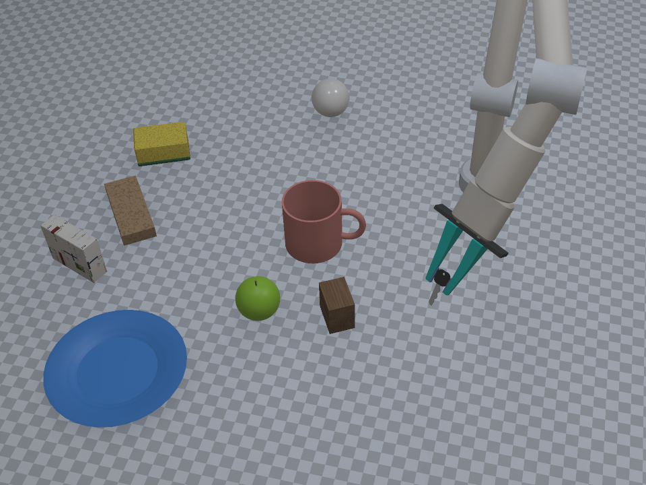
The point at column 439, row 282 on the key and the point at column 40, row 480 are 55.5 cm apart.
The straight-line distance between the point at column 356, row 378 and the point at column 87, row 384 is 35.9 cm.
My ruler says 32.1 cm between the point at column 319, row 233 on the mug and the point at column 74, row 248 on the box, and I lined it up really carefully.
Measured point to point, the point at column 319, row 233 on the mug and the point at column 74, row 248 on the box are 32.1 cm apart.
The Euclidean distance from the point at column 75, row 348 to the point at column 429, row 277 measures 45.3 cm.
